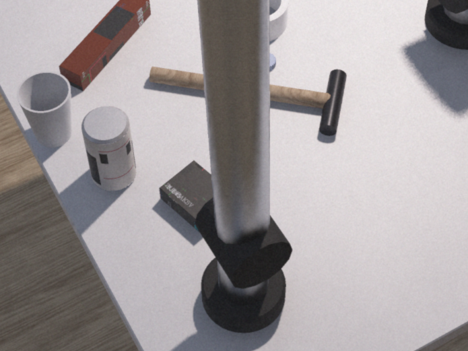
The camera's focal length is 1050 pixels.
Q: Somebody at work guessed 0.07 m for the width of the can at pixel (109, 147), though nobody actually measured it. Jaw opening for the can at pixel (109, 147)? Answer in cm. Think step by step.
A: Distance: about 144.8 cm
Opposite edges: (86, 152), (132, 145)
Size in pixels = sqrt((132 - 86)^2 + (152 - 145)^2) = 47 px
Actual size = distance * size in pixels / focal length = 144.8 * 47 / 1050 = 6.5 cm
